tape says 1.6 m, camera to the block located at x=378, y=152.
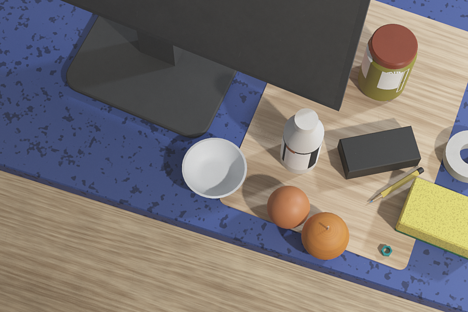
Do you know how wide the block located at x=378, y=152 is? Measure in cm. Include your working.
Depth ≈ 160.0 cm (your figure)
Edge pixels: (375, 132), (382, 172)
Size in the image = √((382 - 375)² + (172 - 132)²) = 41 px
Focal length ≈ 930 px
True size = depth · size in the image / focal length = 160.0 · 41 / 930 = 7.1 cm
